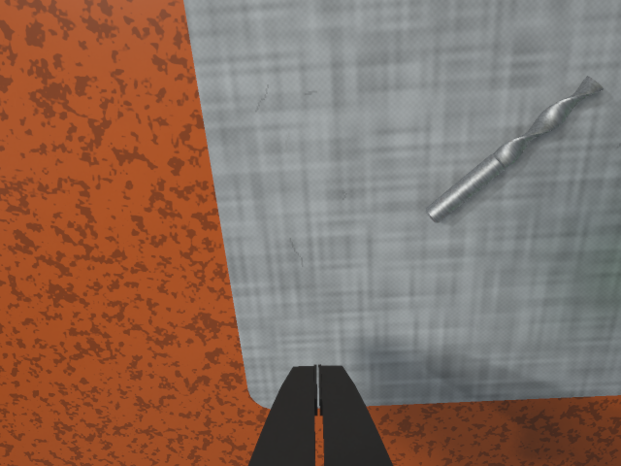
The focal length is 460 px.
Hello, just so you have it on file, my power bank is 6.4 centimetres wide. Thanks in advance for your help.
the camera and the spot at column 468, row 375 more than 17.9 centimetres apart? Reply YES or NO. YES
